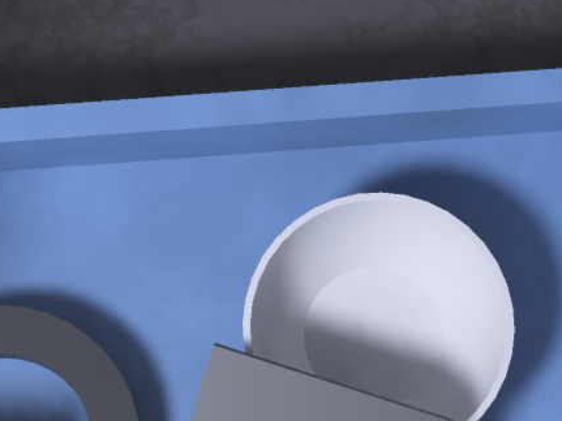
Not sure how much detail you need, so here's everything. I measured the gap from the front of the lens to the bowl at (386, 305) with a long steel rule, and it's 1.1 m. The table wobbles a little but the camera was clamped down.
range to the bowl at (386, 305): 1.1 m
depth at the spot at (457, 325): 1.1 m
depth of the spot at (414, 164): 1.1 m
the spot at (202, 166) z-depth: 1.1 m
